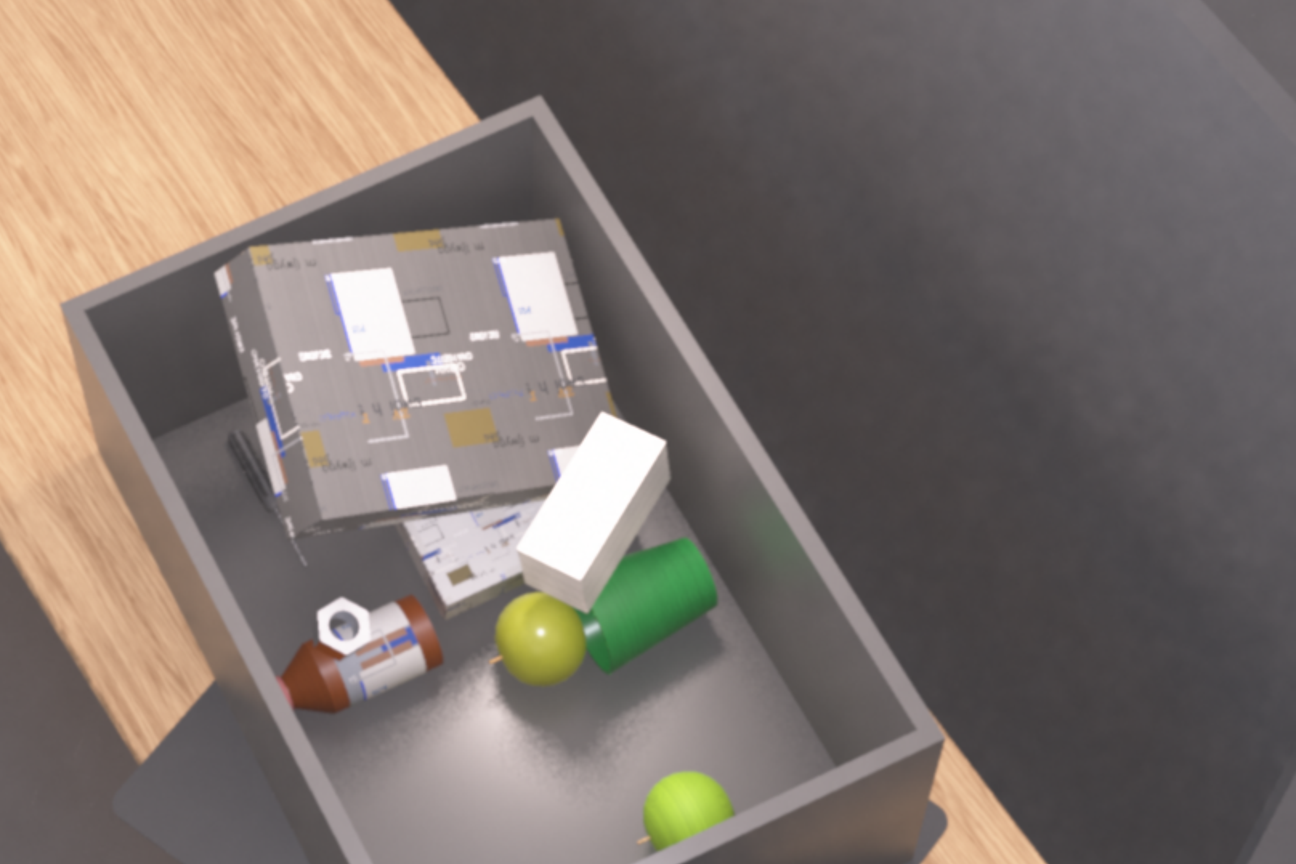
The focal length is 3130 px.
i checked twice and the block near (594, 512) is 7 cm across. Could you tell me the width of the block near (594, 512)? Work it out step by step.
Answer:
True size = 7.0 cm (given)
No estimate is needed, so the answer is 7.0 cm.
